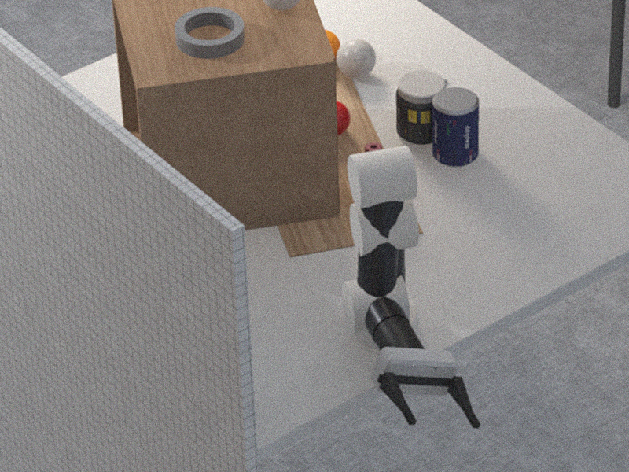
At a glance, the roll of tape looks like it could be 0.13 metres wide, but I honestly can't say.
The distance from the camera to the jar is 4.18 metres.
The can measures 0.07 metres across.
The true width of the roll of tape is 0.1 metres.
